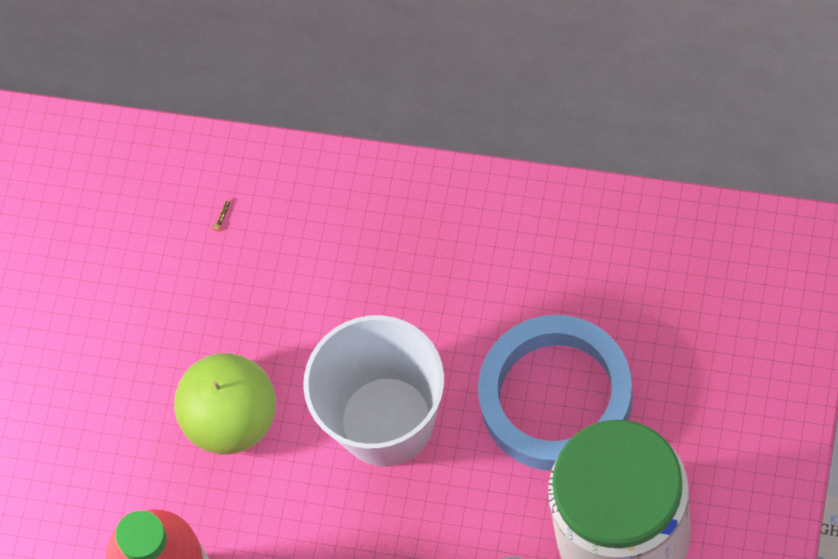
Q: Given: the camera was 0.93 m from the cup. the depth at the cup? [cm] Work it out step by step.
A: Depth ≈ 93.0 cm (as stated)
There's nothing to calculate: the depth is 93.0 cm.
